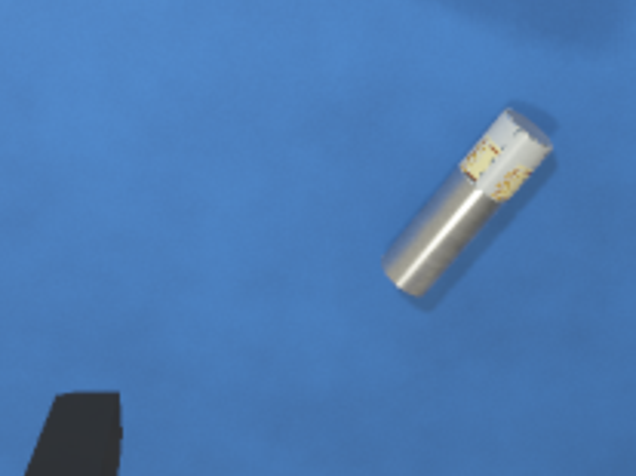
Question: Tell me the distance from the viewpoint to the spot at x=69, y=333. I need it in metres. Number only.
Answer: 0.269

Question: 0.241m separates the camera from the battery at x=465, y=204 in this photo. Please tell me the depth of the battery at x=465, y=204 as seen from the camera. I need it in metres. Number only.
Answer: 0.241

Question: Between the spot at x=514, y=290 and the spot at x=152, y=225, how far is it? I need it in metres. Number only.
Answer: 0.097

